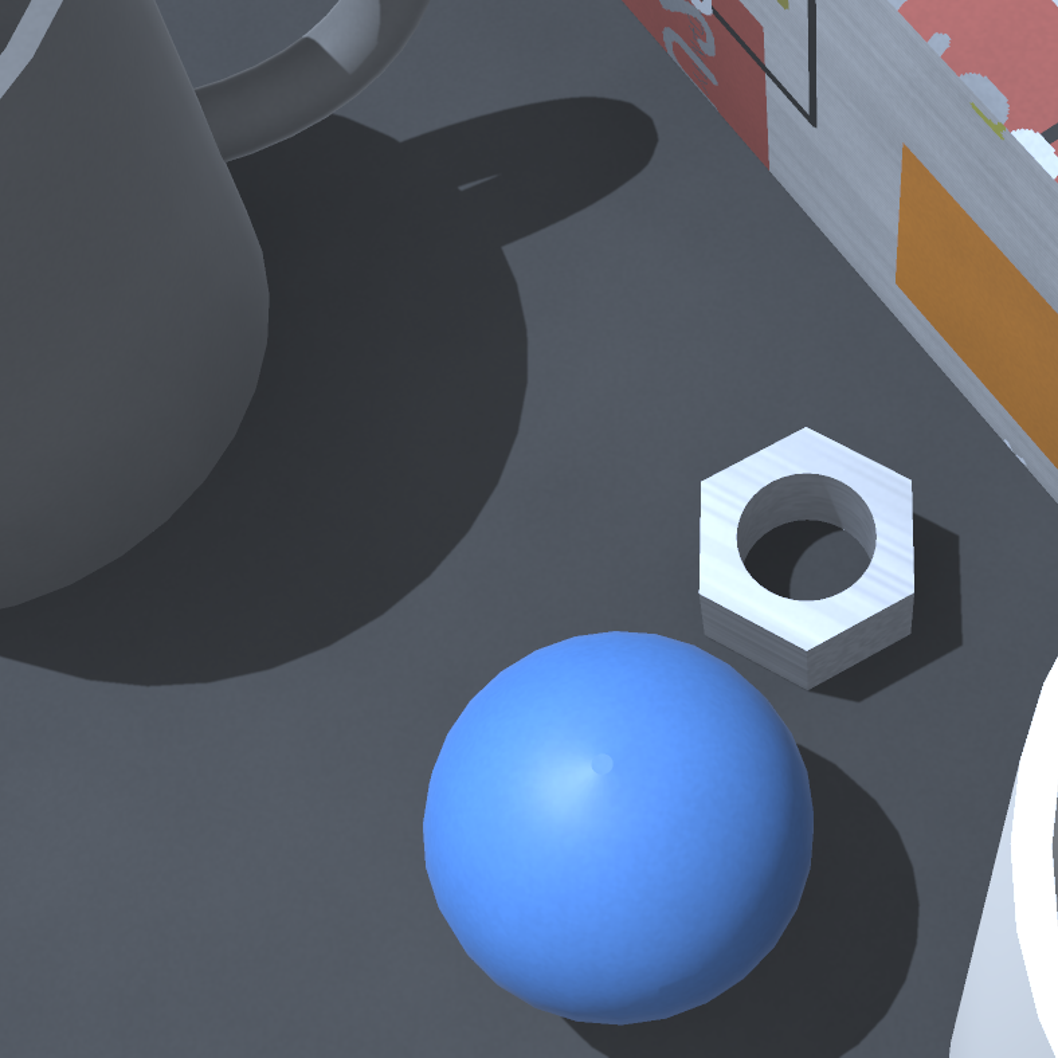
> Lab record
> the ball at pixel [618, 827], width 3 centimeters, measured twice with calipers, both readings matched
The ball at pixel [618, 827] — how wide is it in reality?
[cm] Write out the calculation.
Actual size ~ 3.0 cm (from the question)
Answer: 3.0 cm
